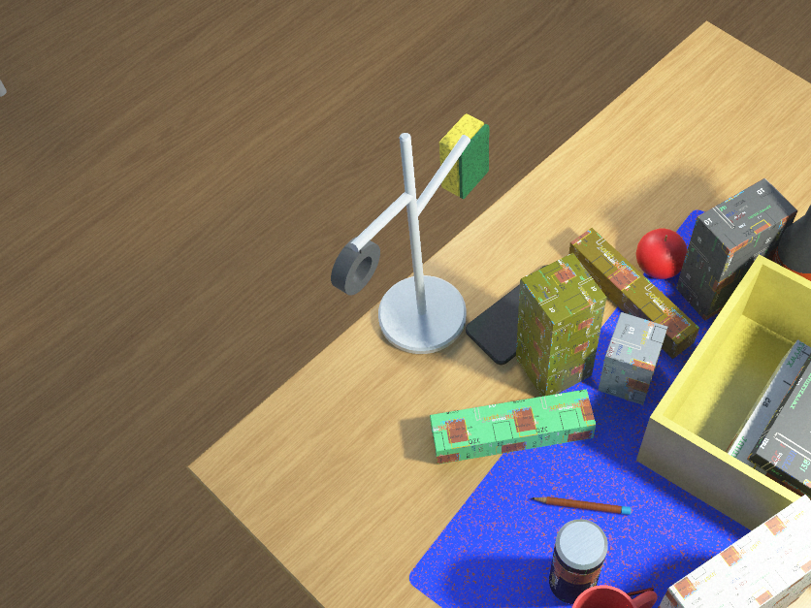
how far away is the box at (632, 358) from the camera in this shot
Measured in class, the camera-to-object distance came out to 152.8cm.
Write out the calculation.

Distance = 152.8 cm (your figure)
No estimate is needed, so the answer is 152.8 cm.
